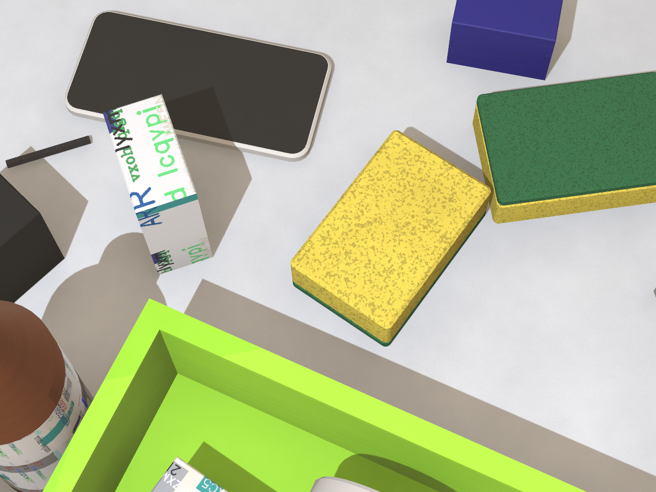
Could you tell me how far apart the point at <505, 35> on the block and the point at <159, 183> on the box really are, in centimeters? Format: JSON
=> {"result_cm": 22}
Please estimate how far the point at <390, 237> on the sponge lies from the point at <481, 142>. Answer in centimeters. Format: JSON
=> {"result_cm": 9}
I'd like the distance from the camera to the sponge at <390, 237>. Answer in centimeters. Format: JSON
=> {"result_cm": 68}
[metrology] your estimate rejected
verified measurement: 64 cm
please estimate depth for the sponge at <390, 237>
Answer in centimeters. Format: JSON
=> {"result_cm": 64}
